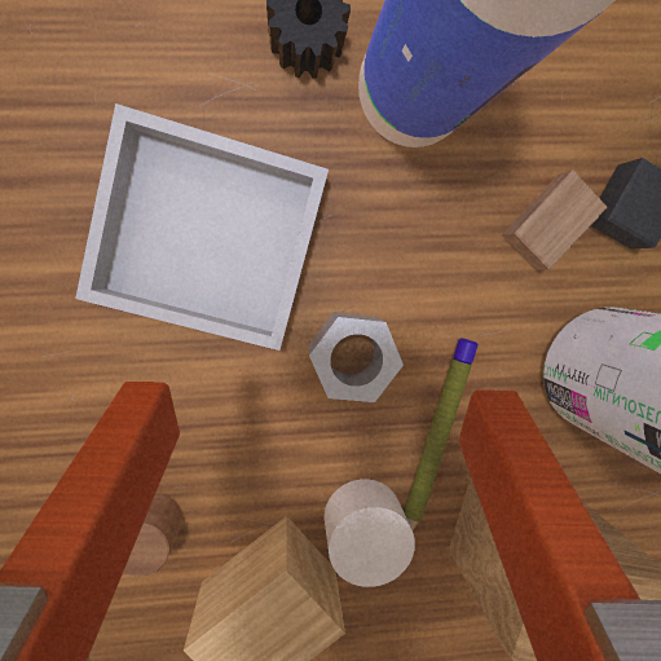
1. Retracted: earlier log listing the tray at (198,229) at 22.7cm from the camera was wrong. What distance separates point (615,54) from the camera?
~19.5cm.
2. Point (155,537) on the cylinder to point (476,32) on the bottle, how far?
~22.5cm.
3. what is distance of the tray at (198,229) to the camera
~18.5cm.
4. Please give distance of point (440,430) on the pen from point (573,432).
~8cm.
